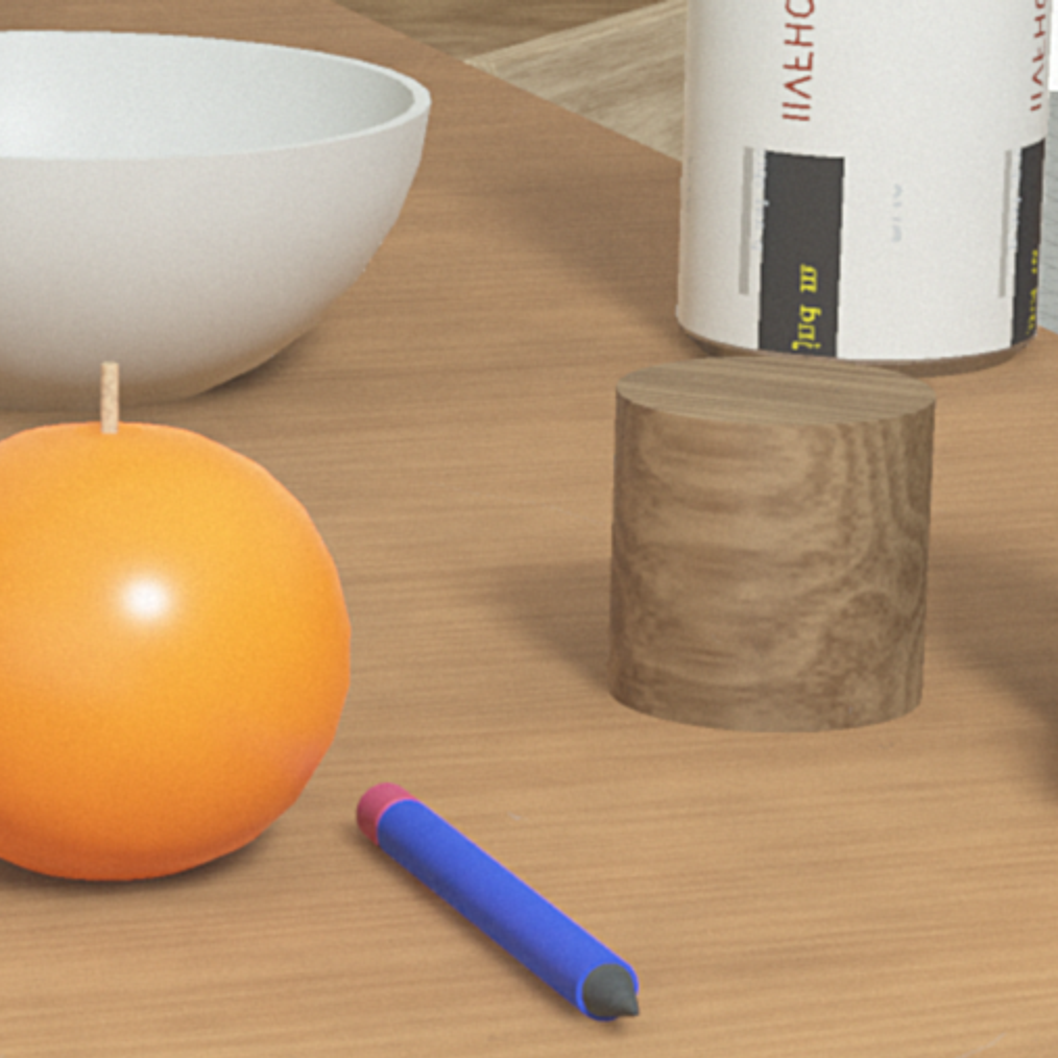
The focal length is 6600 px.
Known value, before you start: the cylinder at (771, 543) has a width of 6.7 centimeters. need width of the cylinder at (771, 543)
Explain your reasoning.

Physical size = 6.7 cm (your figure)
There's nothing to calculate: the width is 6.7 cm.
